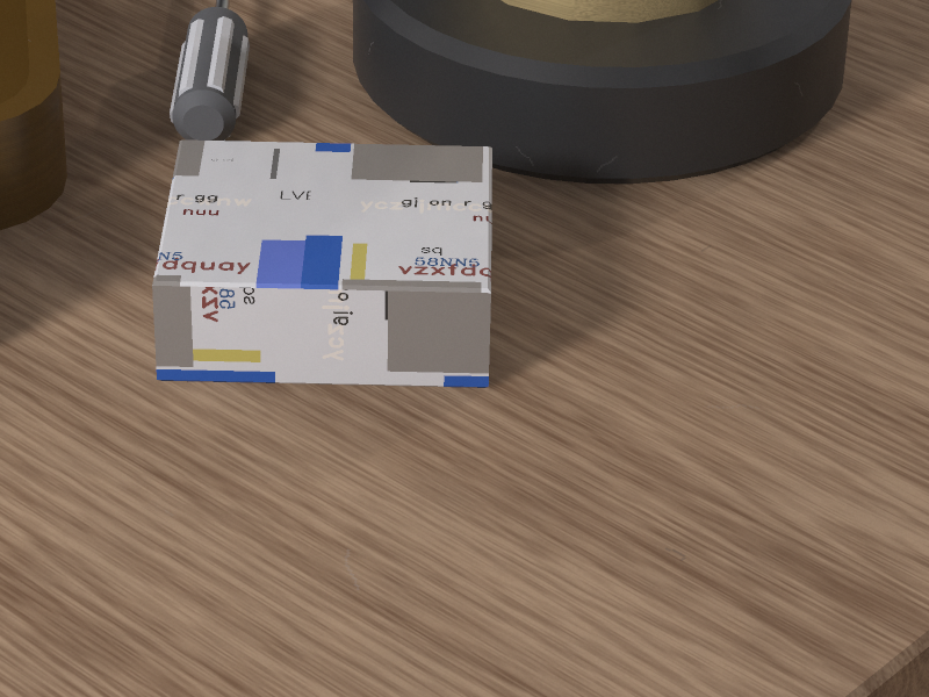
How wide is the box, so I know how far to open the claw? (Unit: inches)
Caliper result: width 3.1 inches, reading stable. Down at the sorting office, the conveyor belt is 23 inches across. 3.1 inches
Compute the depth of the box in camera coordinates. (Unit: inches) 26.8 inches
